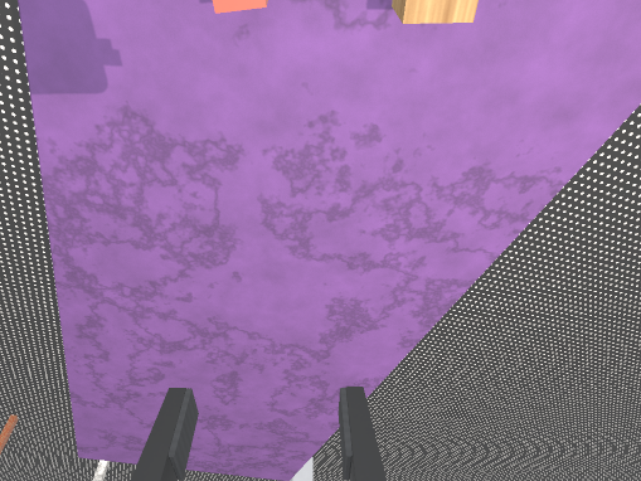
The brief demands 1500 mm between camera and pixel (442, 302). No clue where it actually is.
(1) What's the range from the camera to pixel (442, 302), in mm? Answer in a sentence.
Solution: The camera sees pixel (442, 302) at a depth of 590 mm.
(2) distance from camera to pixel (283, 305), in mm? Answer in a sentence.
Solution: The range from the camera to pixel (283, 305) is 584 mm.
